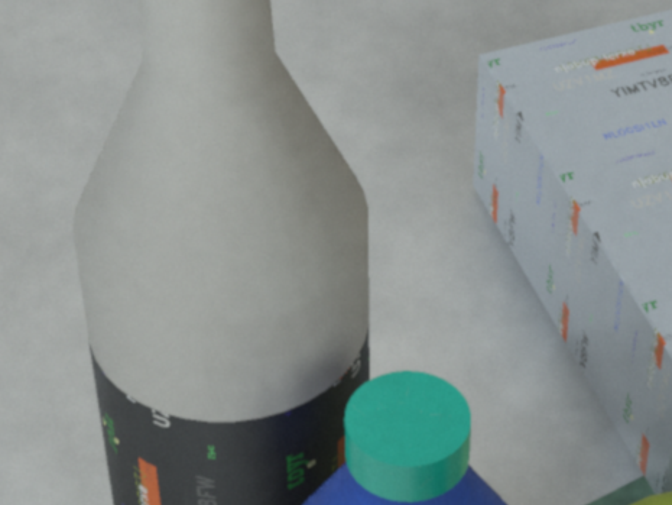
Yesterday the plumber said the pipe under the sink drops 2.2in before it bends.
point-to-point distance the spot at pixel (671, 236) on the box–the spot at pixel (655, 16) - 4.8in
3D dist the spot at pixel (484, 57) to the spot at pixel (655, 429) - 6.4in
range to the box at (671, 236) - 26.8in
